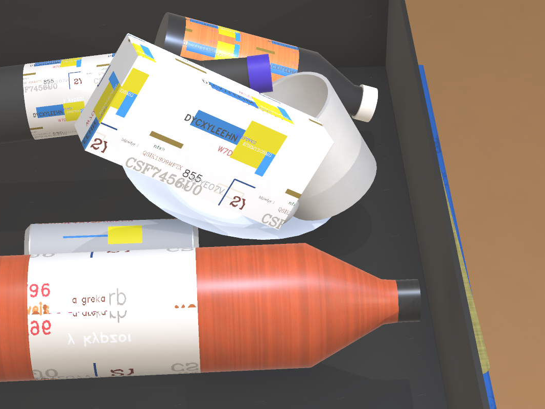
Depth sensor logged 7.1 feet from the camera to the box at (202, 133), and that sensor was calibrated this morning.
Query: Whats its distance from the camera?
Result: 7.1 feet.
